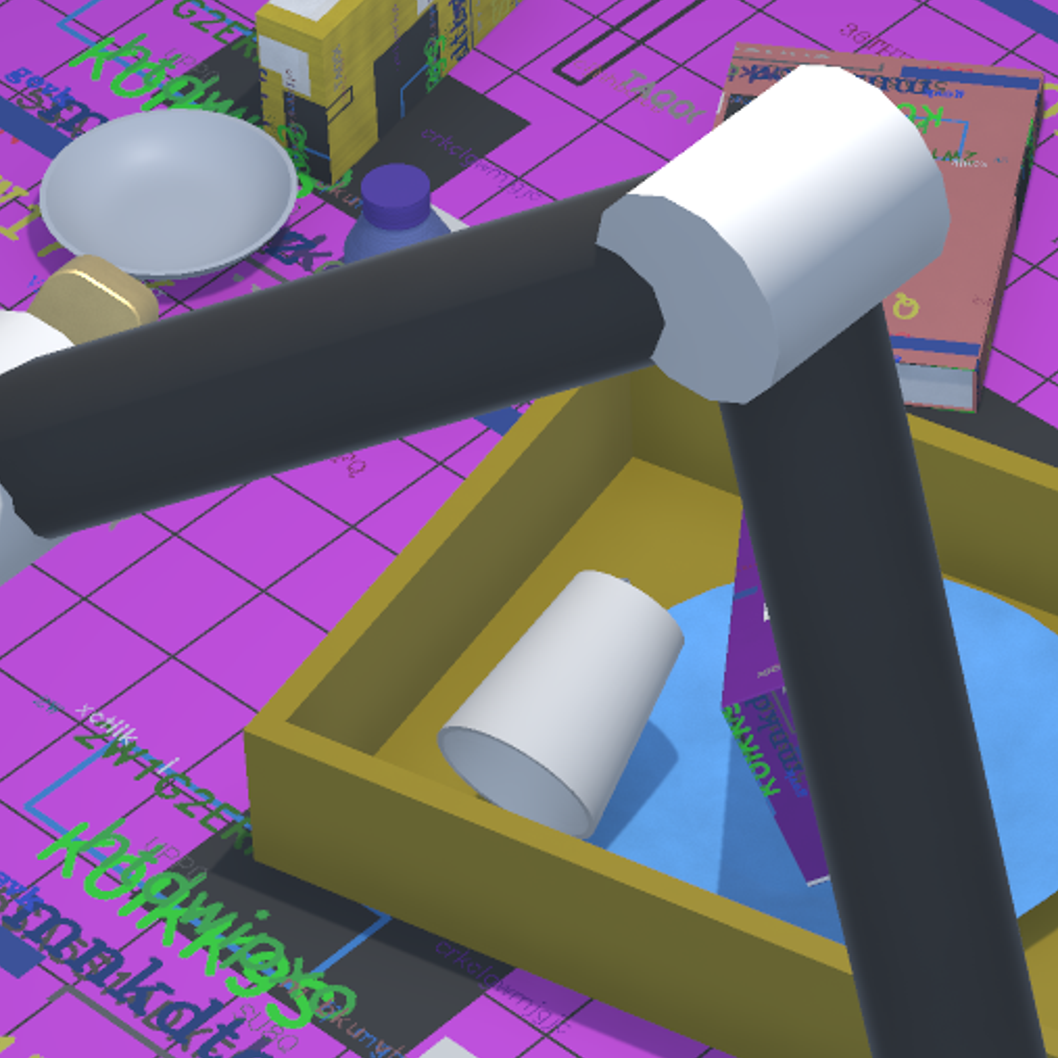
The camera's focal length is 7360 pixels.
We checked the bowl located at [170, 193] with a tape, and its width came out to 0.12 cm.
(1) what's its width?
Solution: That 0.12 cm doesn't fit this picture. I'd estimate 0.12 metres.
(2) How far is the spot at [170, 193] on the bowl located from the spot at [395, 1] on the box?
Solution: 0.14 metres
